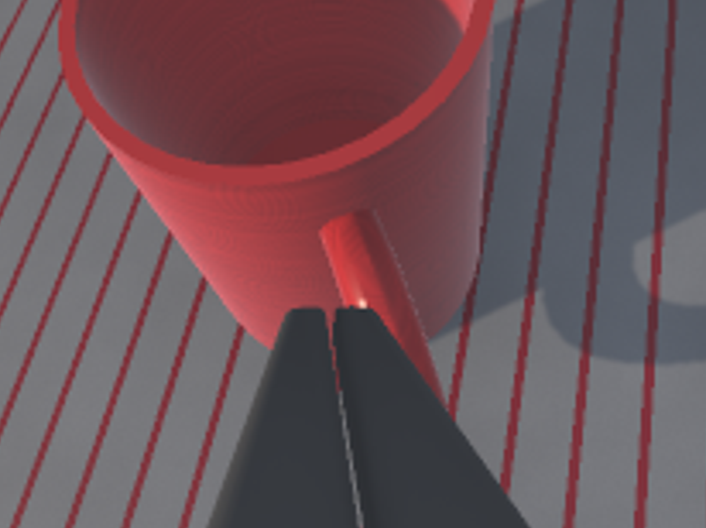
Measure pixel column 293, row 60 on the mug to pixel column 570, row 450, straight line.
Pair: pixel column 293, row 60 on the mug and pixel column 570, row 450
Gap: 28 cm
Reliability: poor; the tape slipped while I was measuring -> approximately 11.1 cm
